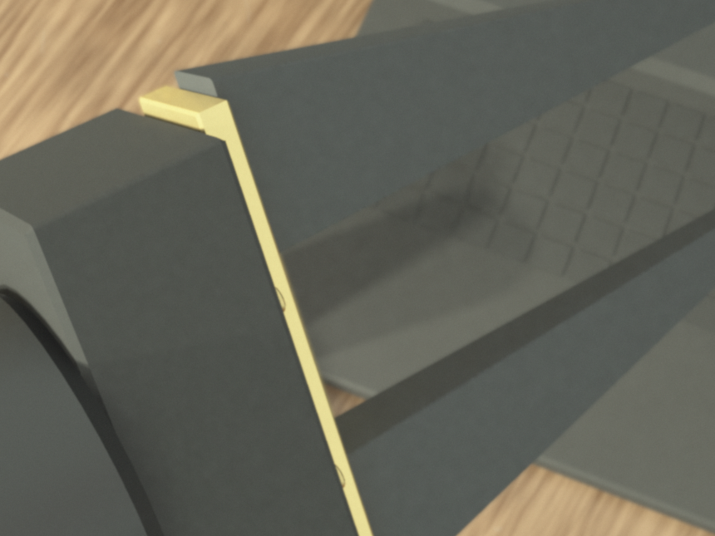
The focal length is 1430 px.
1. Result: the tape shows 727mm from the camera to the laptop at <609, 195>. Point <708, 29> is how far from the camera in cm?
About 73.3 cm.
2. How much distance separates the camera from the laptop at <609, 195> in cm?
72.7 cm.
